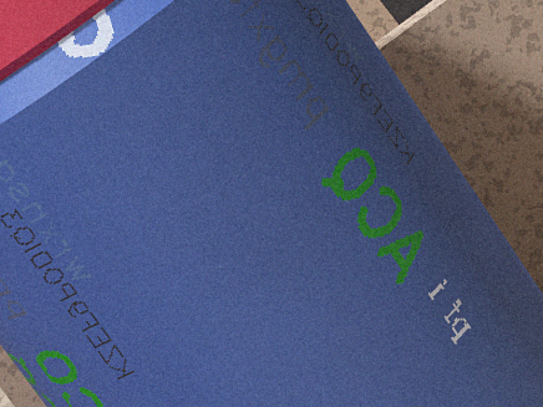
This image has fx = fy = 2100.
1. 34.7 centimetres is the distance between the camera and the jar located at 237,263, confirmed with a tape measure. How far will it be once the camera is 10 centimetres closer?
That comes to 24.7 centimetres.
